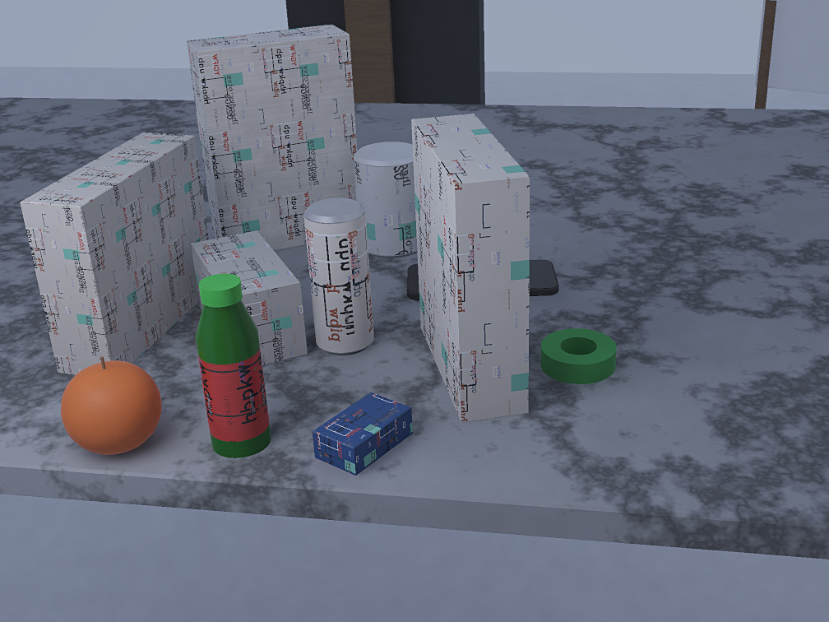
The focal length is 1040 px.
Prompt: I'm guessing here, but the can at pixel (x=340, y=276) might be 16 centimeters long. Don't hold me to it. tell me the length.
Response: 14 centimeters.

